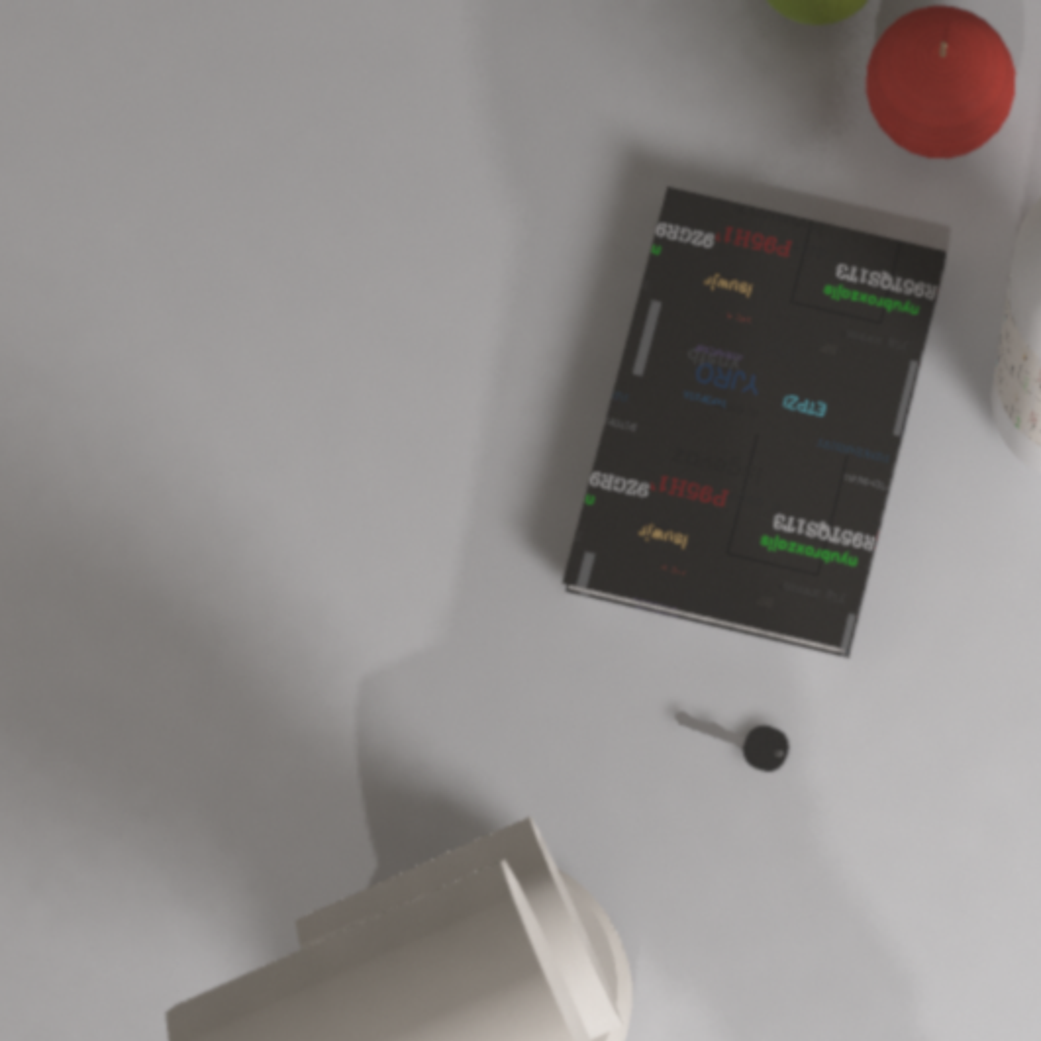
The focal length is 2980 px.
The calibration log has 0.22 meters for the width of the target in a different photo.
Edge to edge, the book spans 0.13 meters.
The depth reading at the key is 1.31 meters.
